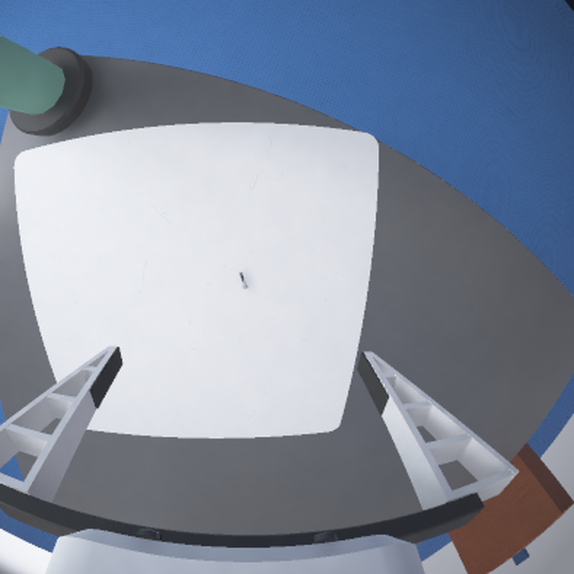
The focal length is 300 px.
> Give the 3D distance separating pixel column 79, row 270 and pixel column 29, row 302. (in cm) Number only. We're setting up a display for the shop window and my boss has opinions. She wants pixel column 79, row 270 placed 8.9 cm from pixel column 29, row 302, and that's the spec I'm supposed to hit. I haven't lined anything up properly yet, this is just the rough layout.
8.4
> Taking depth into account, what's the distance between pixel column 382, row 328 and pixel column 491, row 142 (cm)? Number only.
132.1
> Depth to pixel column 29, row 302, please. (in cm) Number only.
23.8
